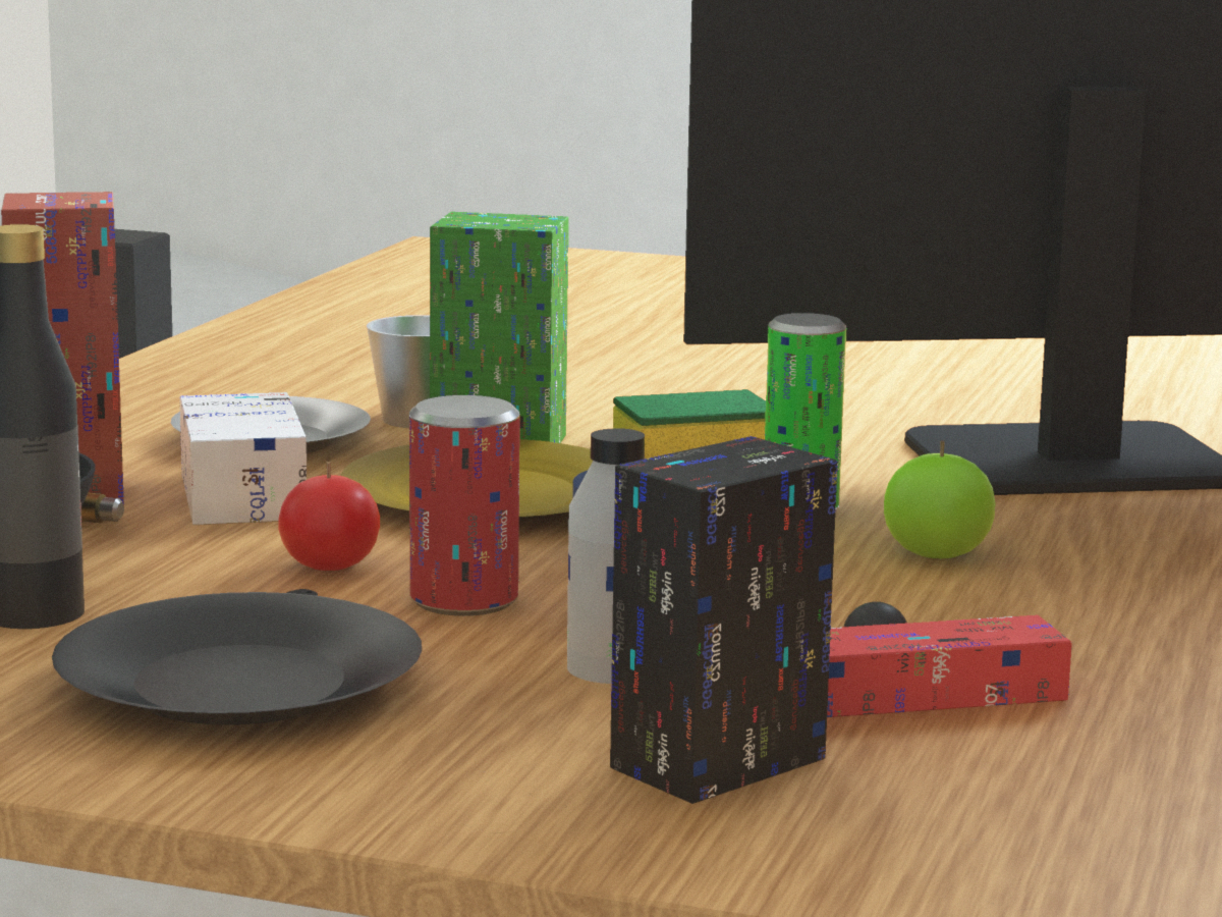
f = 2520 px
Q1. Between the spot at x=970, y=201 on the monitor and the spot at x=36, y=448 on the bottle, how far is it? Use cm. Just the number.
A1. 72

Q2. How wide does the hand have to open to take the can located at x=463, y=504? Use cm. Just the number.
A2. 6

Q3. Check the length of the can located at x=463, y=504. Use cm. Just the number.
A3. 13

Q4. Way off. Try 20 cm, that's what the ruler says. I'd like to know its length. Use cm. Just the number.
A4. 20

